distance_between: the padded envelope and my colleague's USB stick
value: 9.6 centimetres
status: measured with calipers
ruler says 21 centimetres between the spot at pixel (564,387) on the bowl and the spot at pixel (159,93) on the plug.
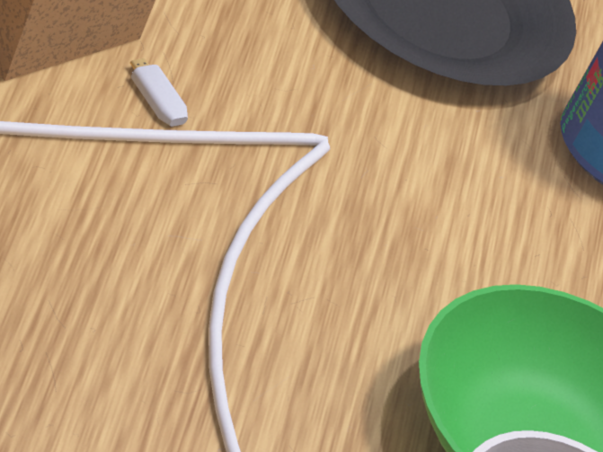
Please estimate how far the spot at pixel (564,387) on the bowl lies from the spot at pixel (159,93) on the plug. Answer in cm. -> 21
